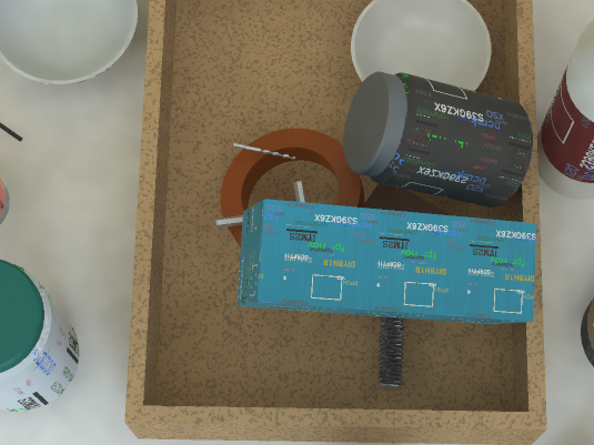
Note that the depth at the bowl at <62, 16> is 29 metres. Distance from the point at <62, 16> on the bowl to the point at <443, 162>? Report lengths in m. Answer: It comes to 0.367 metres.
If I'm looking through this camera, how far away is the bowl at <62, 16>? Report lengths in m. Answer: I think there's been a mix-up: it looks like 1.129 metres, not 29 metres.
